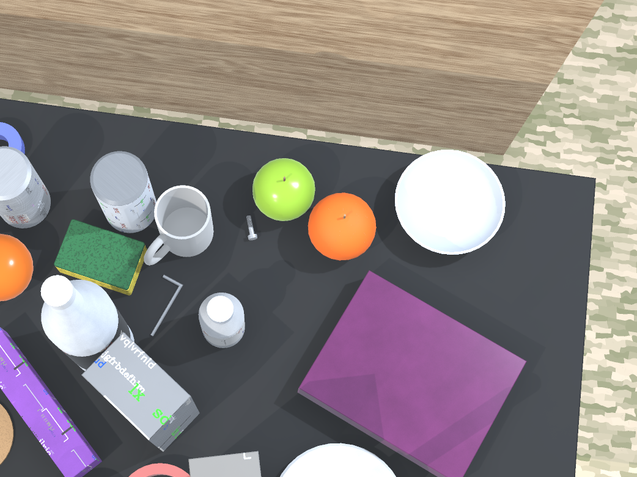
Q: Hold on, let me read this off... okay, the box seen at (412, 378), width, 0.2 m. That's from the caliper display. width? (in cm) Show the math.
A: Real span: about 20.0 cm (your figure)
No estimate is needed, so the answer is 20.0 cm.
